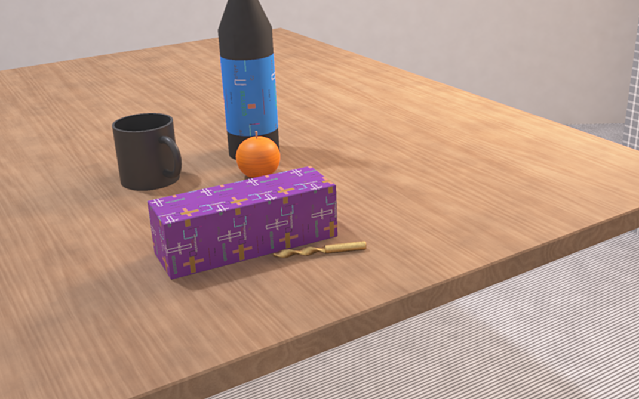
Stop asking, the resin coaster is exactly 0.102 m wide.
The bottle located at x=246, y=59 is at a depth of 1.042 m.
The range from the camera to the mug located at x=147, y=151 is 1 m.
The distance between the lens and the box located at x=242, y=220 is 0.817 m.
